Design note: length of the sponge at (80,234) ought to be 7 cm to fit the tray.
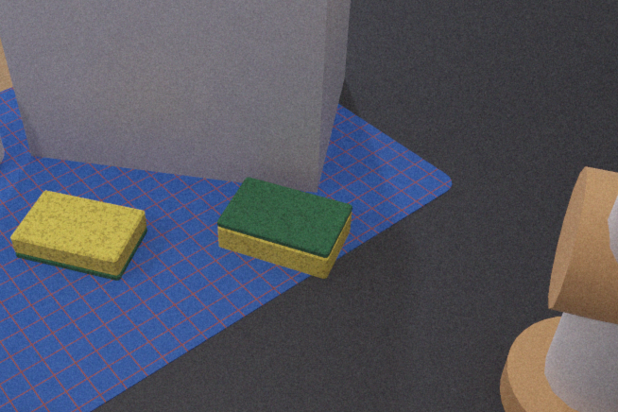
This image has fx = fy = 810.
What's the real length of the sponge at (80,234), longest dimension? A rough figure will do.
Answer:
Probably 11 cm.
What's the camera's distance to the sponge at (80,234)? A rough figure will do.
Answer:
Approximately 72 cm.
